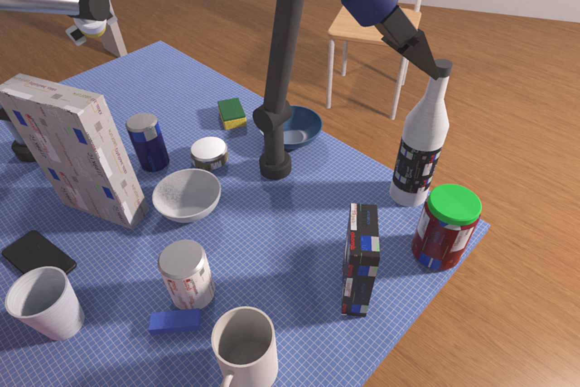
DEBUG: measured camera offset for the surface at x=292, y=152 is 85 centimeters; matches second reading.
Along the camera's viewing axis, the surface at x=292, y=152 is 85 centimeters out.
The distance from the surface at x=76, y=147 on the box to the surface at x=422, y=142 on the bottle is 51.7 centimeters.
